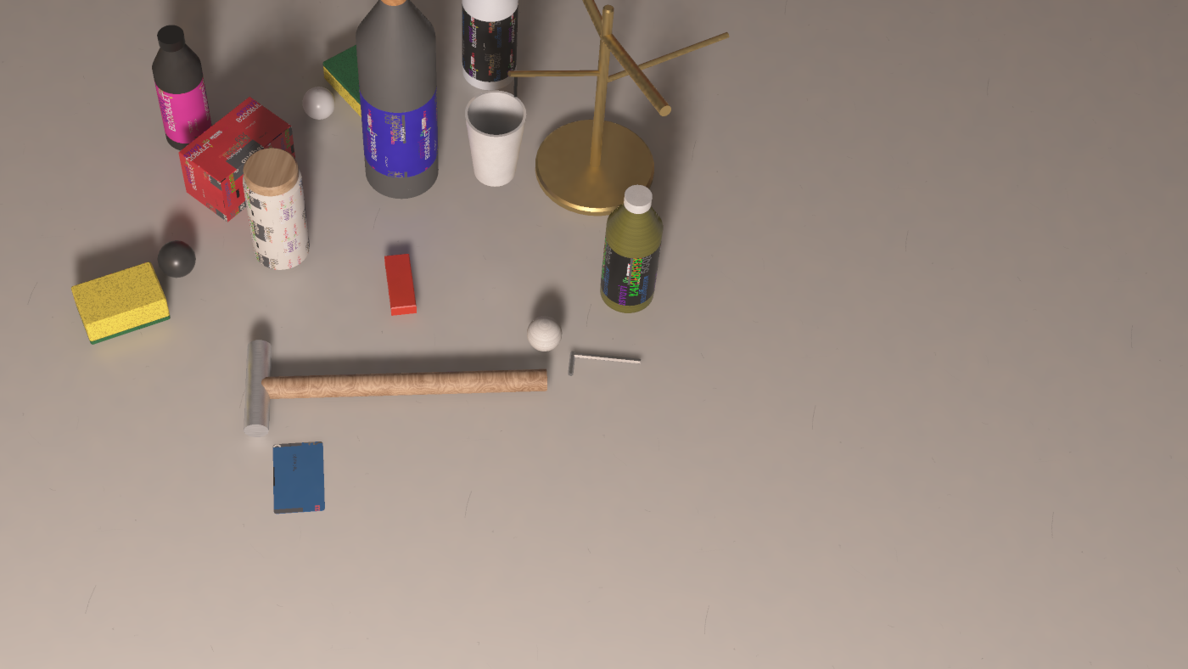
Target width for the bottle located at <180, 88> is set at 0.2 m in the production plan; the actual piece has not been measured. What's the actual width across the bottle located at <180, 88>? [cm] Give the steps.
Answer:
Depth ~ 215.8 cm
Opposite edges: (156, 91), (203, 81)
Span in the image = sqrt((203 - 156)**2 + (91 - 81)**2) = 48 px
Focal length ~ 1860 px
True span = depth * span in the image / focal length = 215.8 * 48 / 1860 = 5.6 cm
